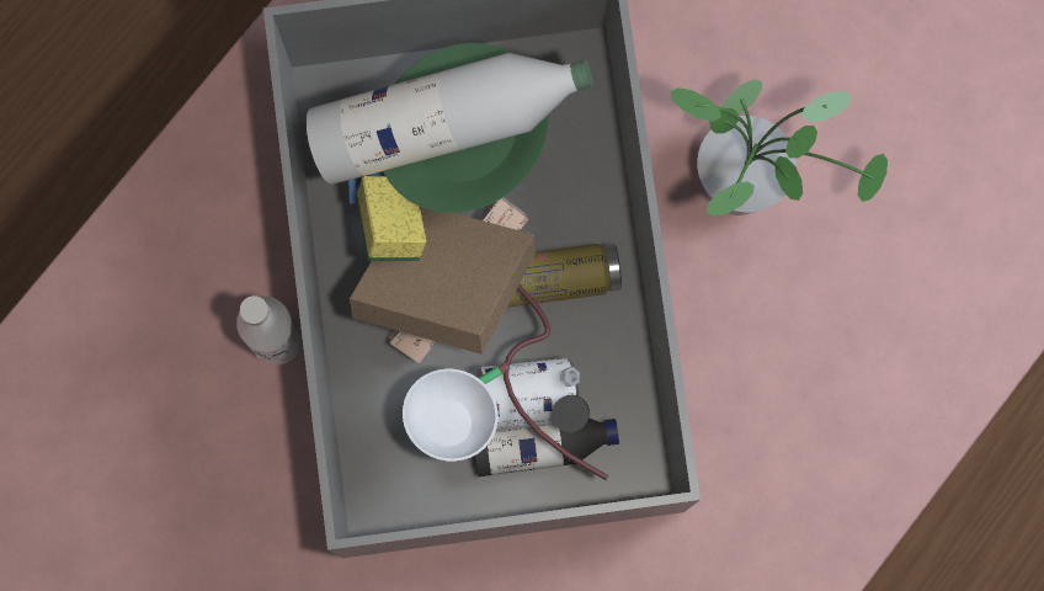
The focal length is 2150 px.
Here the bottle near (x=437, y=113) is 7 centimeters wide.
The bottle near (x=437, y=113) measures 7 centimeters across.
